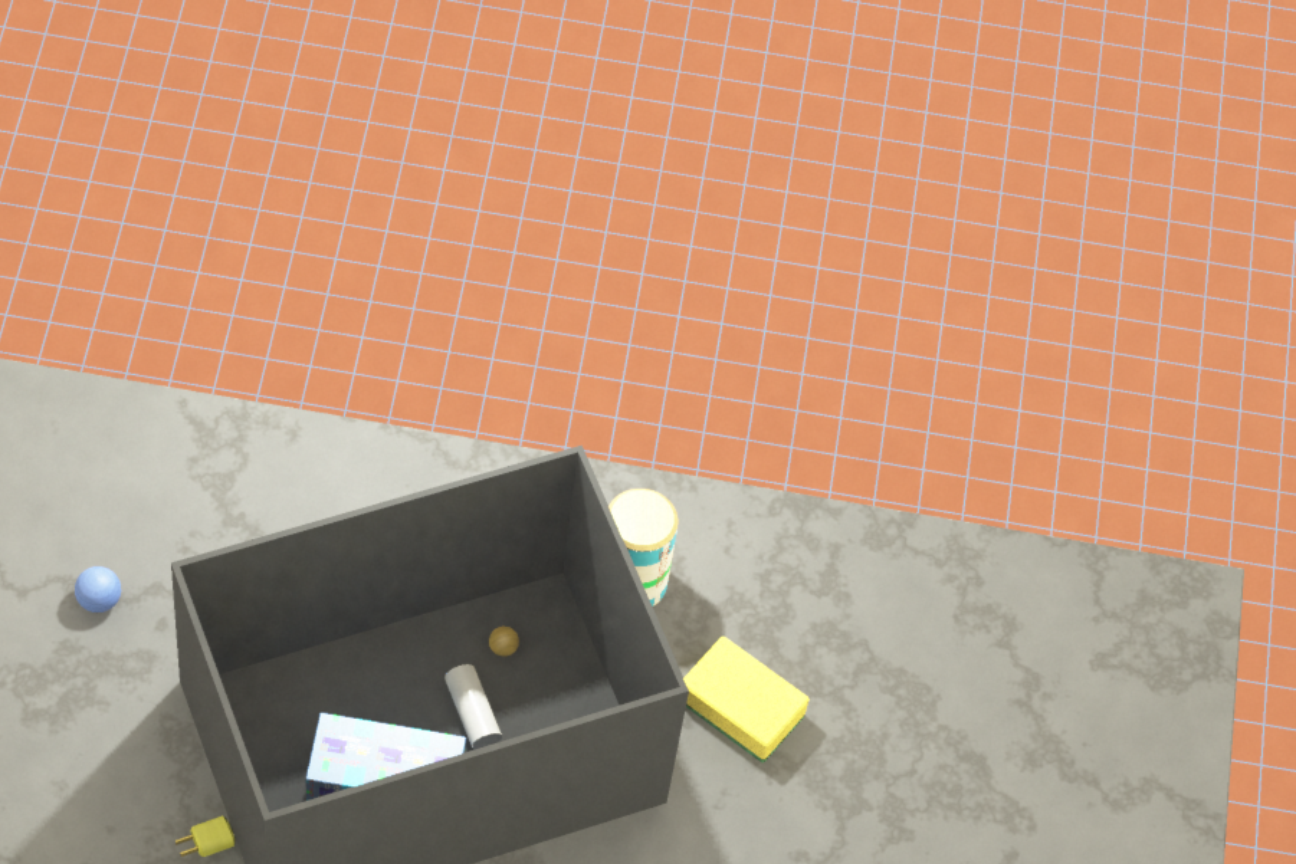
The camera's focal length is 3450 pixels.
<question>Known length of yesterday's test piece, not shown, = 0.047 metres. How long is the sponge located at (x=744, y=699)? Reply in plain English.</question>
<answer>0.11 metres.</answer>
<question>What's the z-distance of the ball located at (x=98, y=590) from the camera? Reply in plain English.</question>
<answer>Its depth is about 3.17 metres.</answer>
